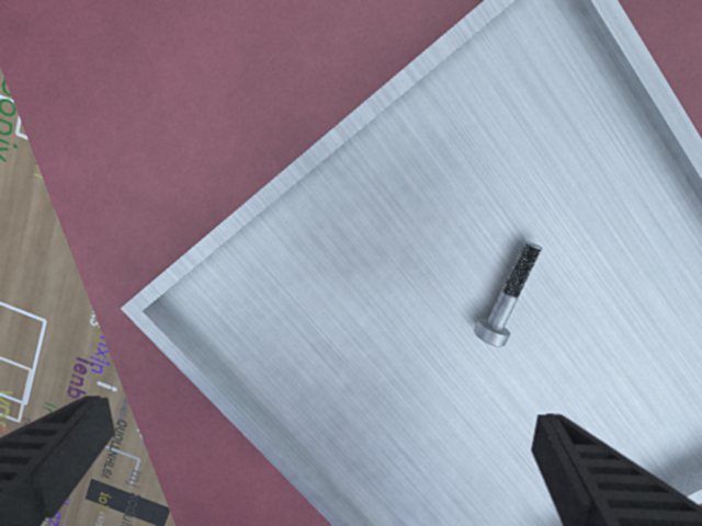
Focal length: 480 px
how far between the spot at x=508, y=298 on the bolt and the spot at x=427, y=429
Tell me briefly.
~8.2cm

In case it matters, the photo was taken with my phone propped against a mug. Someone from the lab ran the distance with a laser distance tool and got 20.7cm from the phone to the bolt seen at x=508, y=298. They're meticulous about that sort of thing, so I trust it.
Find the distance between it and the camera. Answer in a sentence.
The depth is 20.7cm.

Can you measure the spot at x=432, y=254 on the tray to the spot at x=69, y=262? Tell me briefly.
17.3cm

